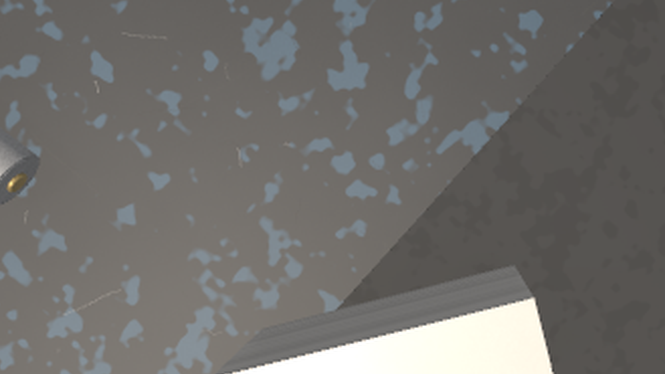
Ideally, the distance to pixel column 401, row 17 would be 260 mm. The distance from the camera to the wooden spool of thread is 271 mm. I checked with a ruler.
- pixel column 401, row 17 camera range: 228 mm.
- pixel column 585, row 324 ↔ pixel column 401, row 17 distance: 104 mm.
